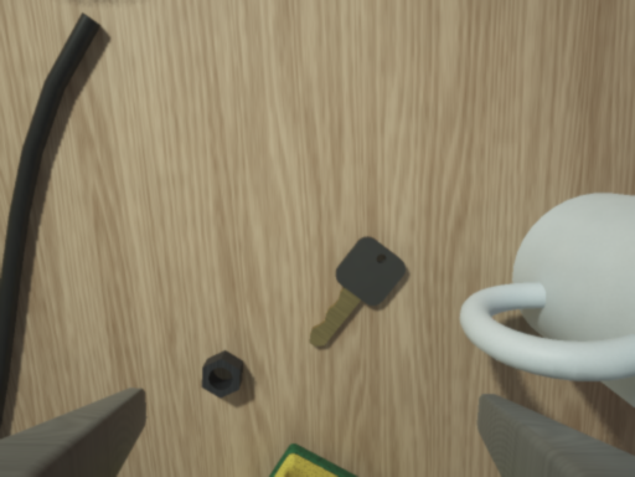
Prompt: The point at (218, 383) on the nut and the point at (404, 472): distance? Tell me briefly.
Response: Around 9.7 cm.

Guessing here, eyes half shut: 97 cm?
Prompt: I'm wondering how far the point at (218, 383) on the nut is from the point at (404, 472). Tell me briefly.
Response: Estimated: 9.7 cm.

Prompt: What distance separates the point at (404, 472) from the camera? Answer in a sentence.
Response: That's 19.4 cm.

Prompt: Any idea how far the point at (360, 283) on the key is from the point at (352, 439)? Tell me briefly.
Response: About 7.6 cm.

